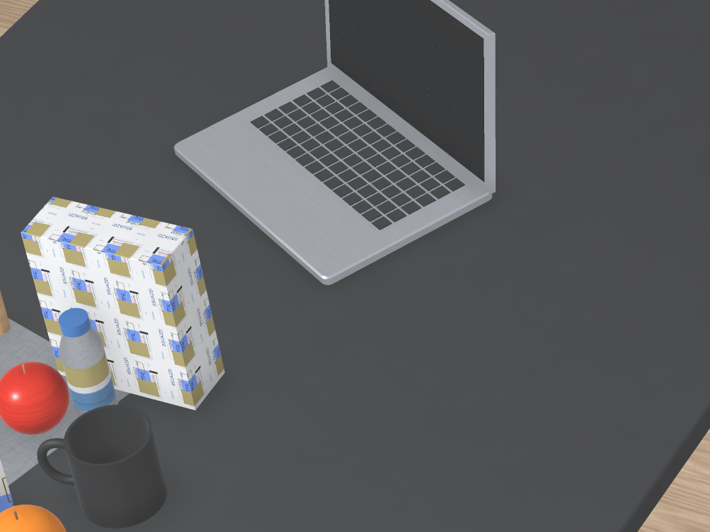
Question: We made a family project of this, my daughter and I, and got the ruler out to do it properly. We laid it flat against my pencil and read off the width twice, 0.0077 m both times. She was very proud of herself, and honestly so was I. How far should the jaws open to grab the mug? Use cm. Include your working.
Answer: Depth ≈ 296.4 cm
Endpoints: (77, 493), (154, 439)
Apparent size = sqrt((154 - 77)^2 + (493 - 439)^2) = 94 px
Focal length ≈ 3070 px
Physical size = depth * apparent size / focal length = 296.4 * 94 / 3070 = 9.1 cm
